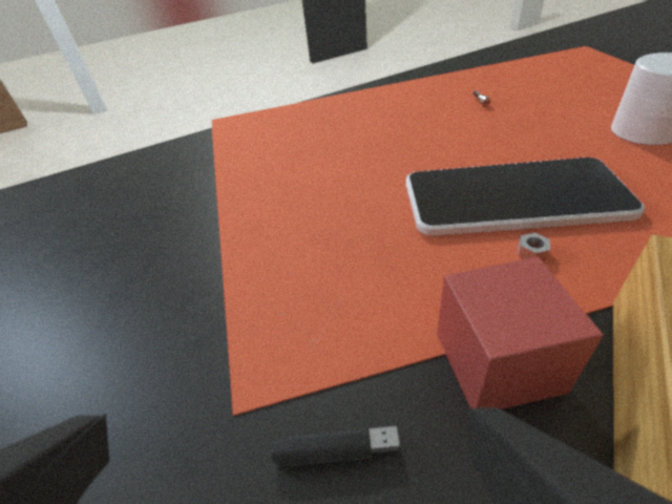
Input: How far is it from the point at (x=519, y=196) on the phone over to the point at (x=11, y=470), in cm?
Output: about 28.8 centimetres
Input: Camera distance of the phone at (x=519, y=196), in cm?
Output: about 28.1 centimetres
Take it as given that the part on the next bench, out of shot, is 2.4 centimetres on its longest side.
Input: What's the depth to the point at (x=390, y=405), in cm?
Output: about 18.9 centimetres
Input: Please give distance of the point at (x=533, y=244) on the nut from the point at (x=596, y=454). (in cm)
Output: about 12.4 centimetres
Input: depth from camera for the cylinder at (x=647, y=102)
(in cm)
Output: about 31.1 centimetres
